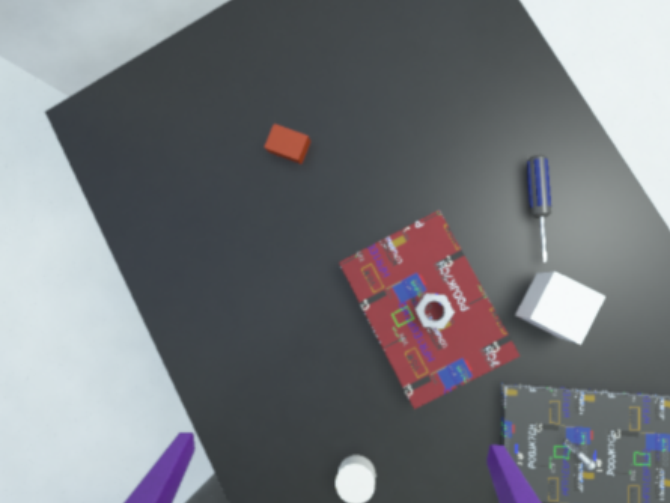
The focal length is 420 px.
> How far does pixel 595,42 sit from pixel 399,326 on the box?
Around 112 cm, point to point.
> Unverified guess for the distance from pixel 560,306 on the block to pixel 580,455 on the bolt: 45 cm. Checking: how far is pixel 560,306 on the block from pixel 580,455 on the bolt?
approx 15 cm
